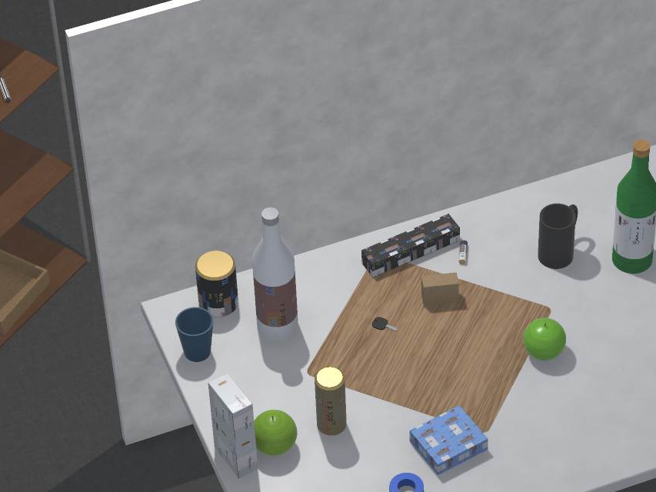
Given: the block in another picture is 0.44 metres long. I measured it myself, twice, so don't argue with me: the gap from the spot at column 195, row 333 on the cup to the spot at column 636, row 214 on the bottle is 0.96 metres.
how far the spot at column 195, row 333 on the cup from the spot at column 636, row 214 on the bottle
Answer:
0.96 metres
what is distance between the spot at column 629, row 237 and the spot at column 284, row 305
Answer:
approximately 0.75 metres
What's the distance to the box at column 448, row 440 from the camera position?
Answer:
approximately 5.18 metres
